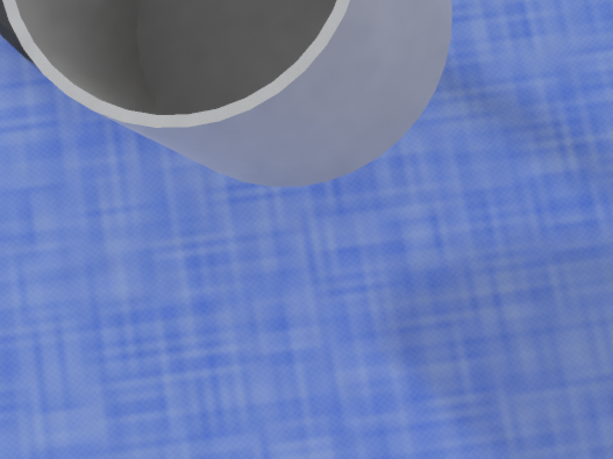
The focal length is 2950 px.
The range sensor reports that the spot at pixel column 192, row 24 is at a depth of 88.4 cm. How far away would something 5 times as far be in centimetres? 442 centimeters.
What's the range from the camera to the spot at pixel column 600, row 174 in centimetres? About 93.4 centimeters.
